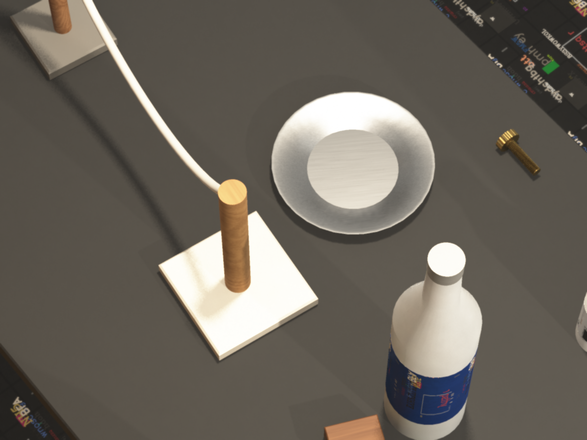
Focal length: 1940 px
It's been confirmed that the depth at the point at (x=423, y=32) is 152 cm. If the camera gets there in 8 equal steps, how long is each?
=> 19 cm.
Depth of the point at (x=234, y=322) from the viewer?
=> 139 cm.
